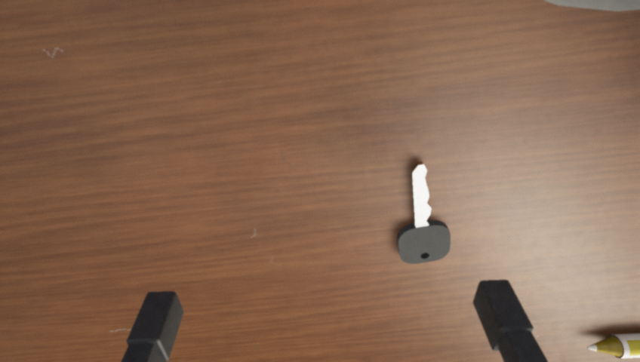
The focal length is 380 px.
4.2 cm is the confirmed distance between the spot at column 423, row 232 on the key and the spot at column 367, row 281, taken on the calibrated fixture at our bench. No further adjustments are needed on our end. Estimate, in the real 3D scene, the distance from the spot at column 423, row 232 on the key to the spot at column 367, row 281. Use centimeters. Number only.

4.2

